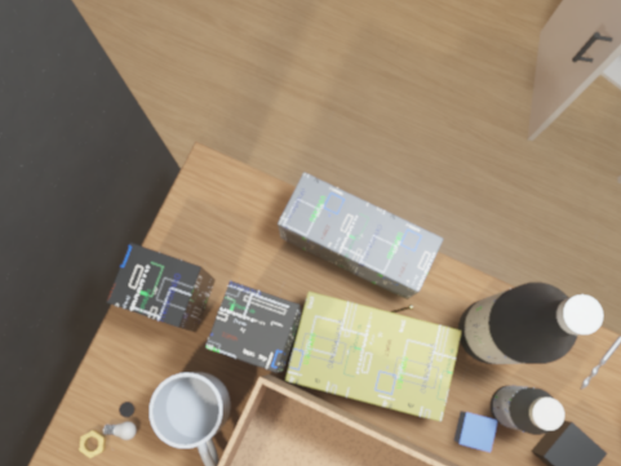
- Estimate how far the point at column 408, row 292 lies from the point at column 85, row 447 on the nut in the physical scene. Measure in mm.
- roughly 404 millimetres
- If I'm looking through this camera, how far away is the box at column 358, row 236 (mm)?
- roughly 800 millimetres
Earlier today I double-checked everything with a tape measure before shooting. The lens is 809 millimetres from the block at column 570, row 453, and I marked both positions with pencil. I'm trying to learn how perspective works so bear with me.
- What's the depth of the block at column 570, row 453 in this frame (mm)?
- 809 millimetres
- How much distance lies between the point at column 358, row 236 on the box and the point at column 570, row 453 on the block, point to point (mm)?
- roughly 327 millimetres
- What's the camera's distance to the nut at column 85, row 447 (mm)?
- roughly 846 millimetres
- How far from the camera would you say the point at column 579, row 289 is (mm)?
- roughly 1738 millimetres
